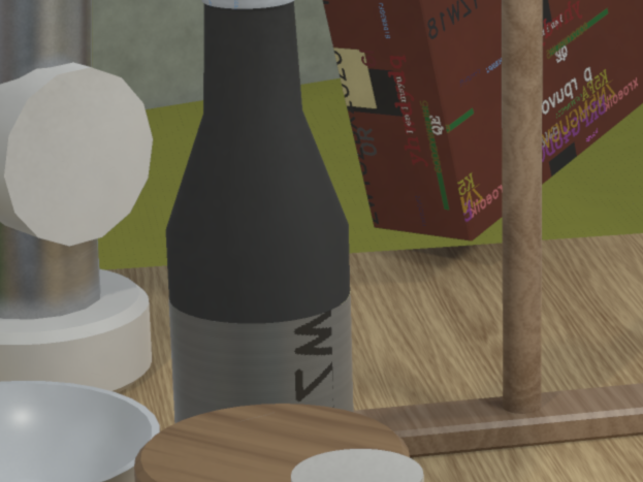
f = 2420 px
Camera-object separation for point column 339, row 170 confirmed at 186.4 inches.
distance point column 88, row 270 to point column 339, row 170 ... 141 inches.
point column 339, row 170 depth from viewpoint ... 186.4 inches.
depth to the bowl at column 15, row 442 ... 41.9 inches.
